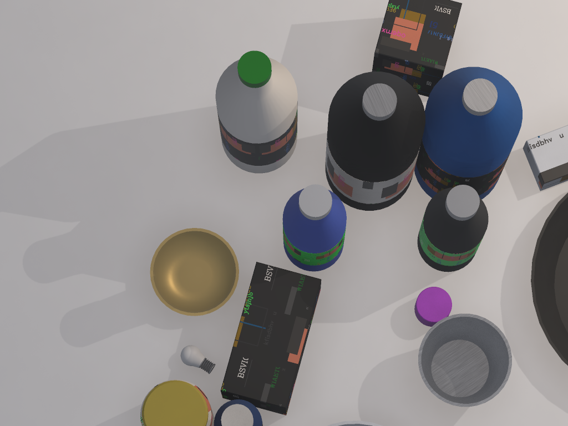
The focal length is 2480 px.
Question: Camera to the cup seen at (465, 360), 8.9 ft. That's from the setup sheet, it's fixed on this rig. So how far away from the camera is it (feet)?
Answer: 8.9 ft

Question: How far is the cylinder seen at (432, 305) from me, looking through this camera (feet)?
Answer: 8.8 ft

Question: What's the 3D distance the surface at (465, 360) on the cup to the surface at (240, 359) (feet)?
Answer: 0.8 ft

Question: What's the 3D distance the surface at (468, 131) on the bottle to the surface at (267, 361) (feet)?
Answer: 1.2 ft

